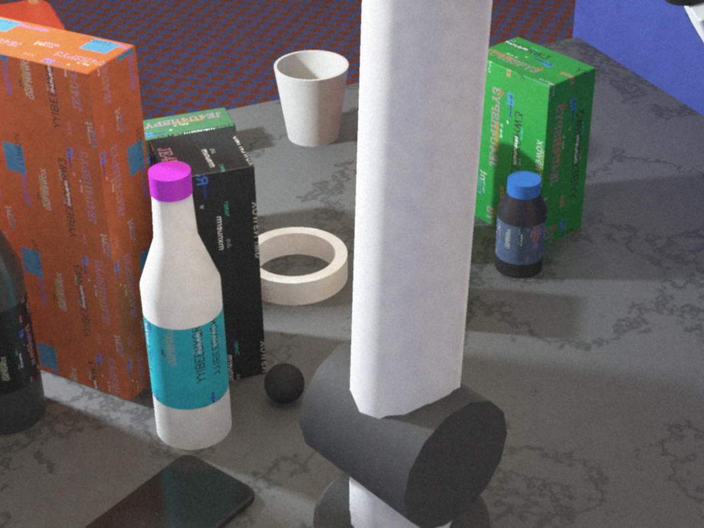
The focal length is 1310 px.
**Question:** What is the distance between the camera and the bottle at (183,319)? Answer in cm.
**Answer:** 95.7

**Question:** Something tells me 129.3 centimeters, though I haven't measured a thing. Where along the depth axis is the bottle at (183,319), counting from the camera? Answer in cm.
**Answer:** 95.7

